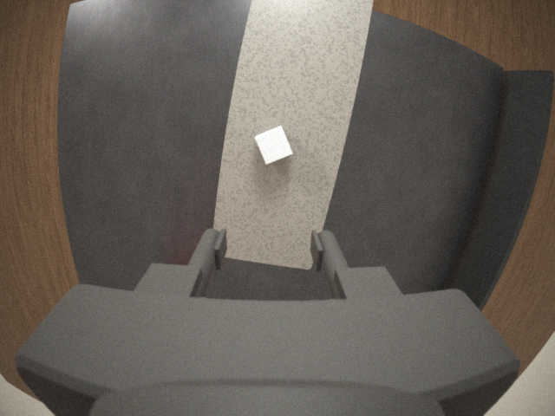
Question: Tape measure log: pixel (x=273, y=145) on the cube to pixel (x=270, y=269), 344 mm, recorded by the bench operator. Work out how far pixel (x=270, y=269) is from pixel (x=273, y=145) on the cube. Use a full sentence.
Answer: As the crow flies, pixel (x=273, y=145) on the cube to pixel (x=270, y=269) is 344 mm.

